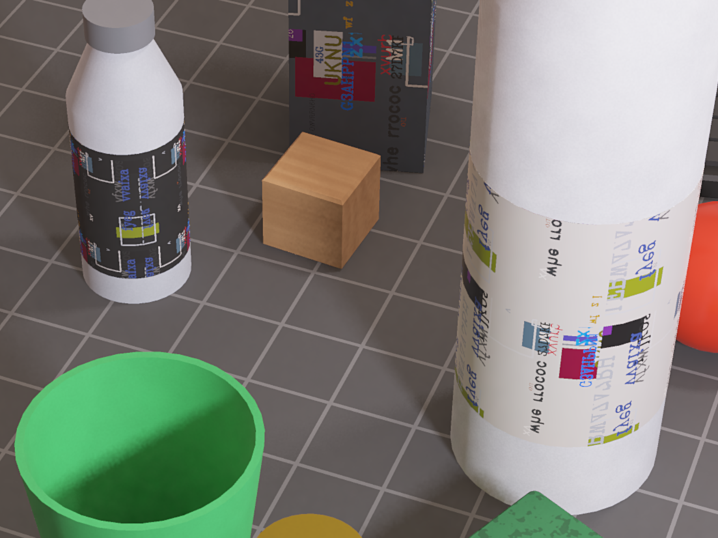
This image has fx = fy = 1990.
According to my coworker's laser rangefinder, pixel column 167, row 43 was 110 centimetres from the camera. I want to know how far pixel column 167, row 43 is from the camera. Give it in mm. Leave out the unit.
1100
